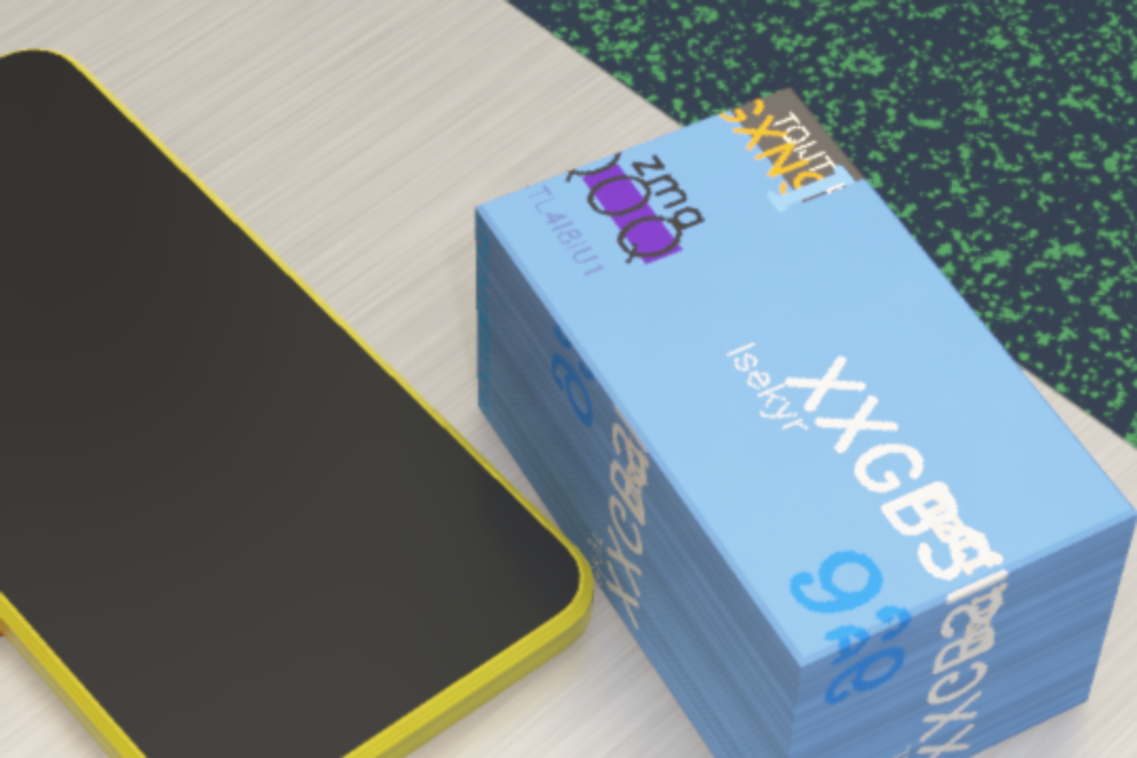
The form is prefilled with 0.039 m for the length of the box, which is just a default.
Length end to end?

0.102 m

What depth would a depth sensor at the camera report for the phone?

0.442 m

